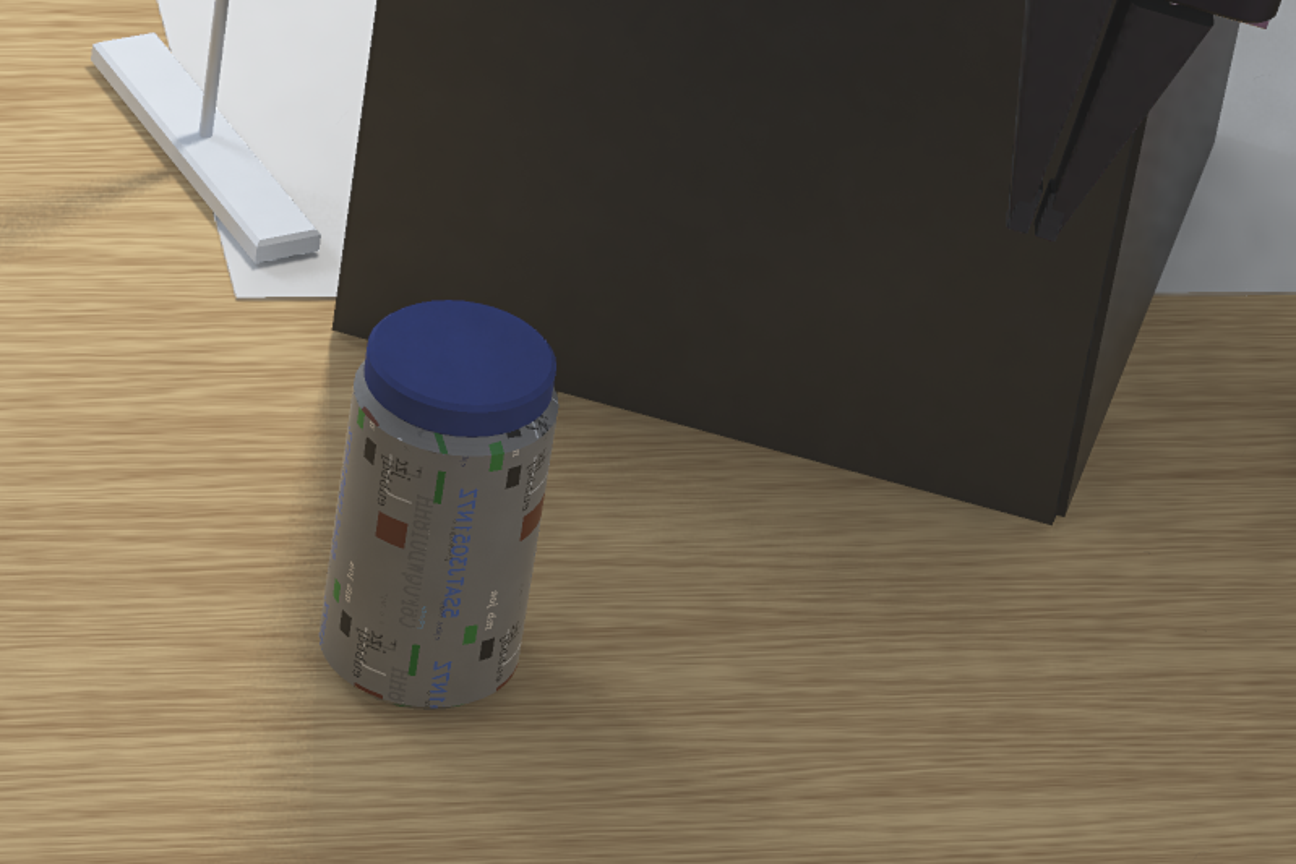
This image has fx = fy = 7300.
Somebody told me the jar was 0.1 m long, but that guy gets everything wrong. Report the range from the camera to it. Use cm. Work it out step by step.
True span ≈ 15.9 cm
Endpoints: (406, 707), (470, 302)
Apparent span = sqrt((470 - 406)^2 + (707 - 302)^2) = 410 px
Distance = focal length * true span / apparent span = 7300 * 15.9 / 410 = 283.1 cm
